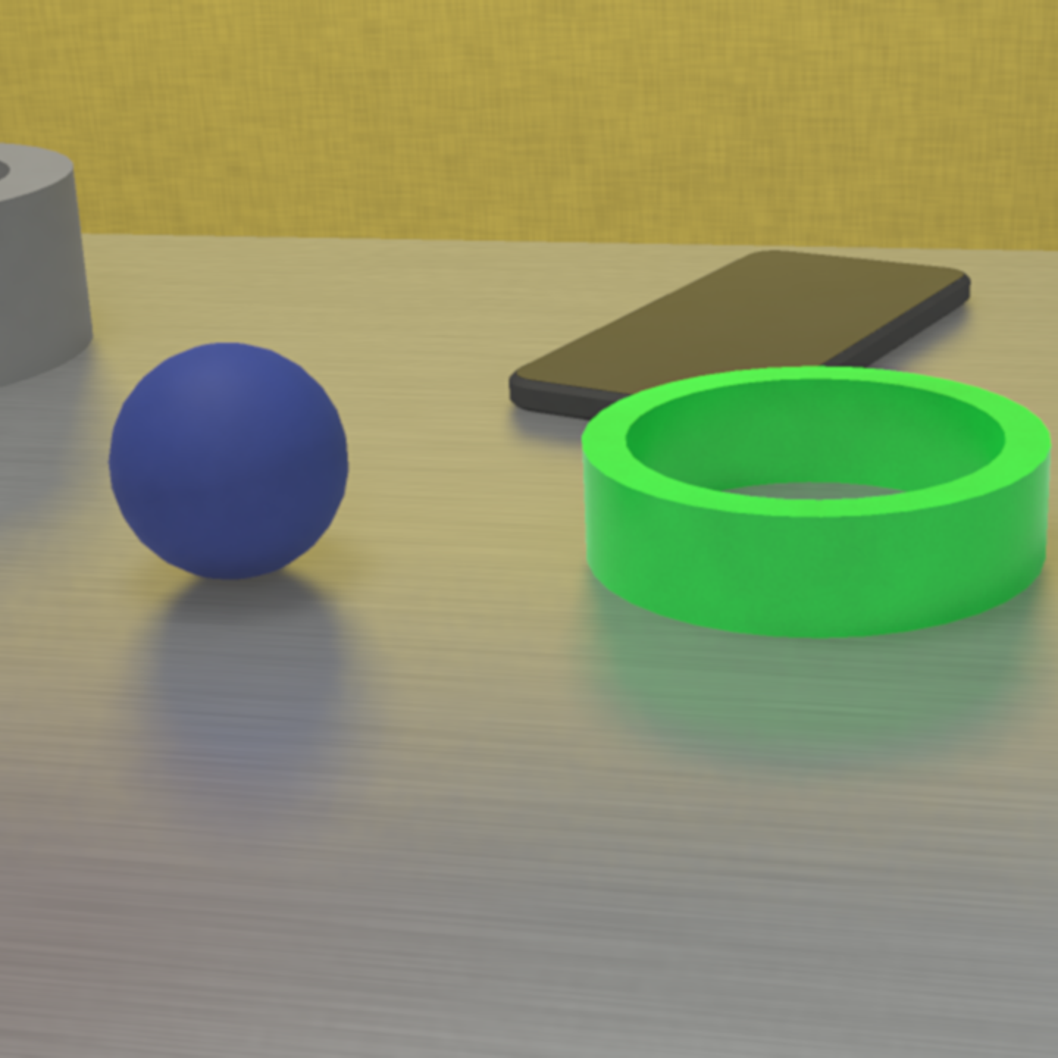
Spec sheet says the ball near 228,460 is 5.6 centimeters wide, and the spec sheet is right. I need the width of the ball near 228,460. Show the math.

True size ≈ 5.6 cm (as stated)
No estimate is needed, so the answer is 5.6 cm.
